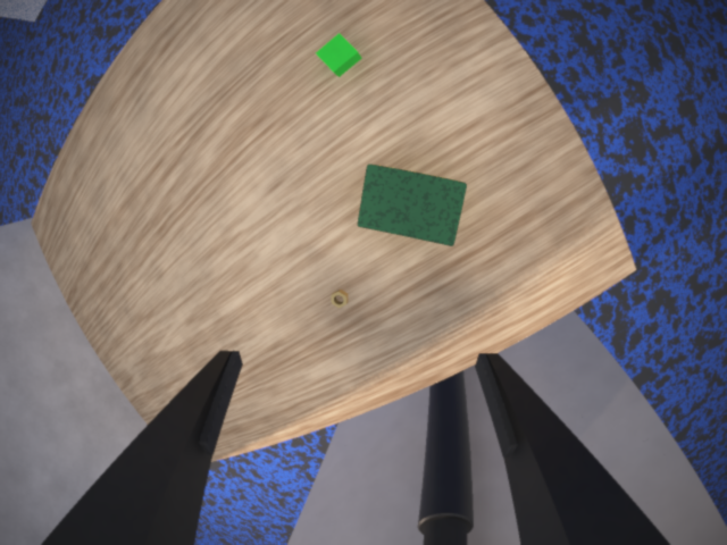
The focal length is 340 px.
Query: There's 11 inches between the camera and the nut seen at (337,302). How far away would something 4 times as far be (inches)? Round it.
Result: 44
